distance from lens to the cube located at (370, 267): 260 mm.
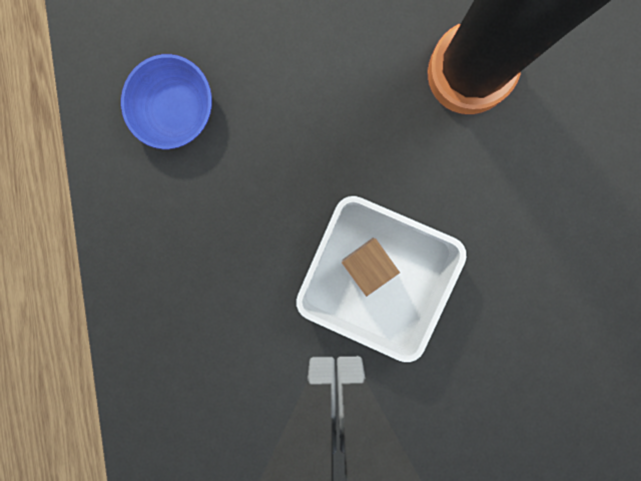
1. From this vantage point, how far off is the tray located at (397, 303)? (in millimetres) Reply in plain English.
289 mm.
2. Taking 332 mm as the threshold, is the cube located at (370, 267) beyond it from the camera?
no
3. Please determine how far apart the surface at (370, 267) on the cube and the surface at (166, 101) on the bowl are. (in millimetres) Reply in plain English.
212 mm
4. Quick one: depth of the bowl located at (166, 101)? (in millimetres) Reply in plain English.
Depth: 297 mm.
